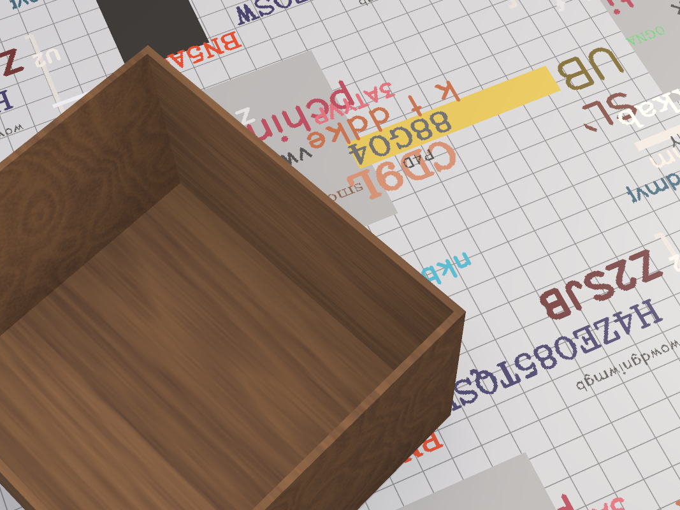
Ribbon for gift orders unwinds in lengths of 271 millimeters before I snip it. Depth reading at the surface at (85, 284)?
about 464 millimeters
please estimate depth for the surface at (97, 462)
about 434 millimeters
